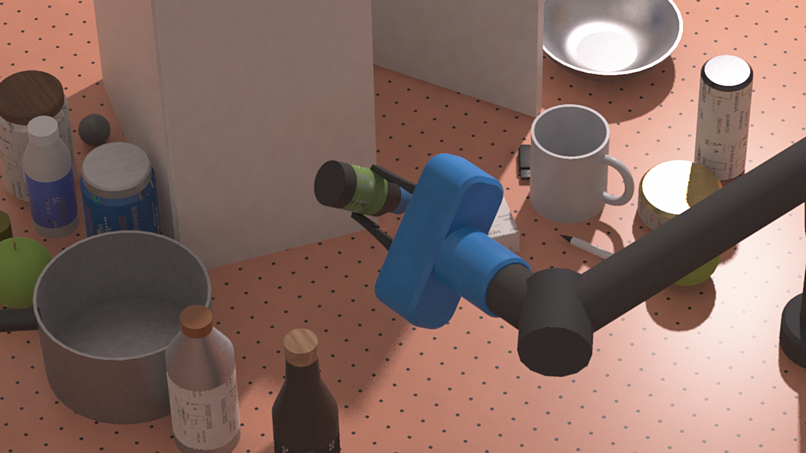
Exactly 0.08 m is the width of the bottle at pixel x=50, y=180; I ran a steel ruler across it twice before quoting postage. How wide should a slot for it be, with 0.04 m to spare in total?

0.12 m.

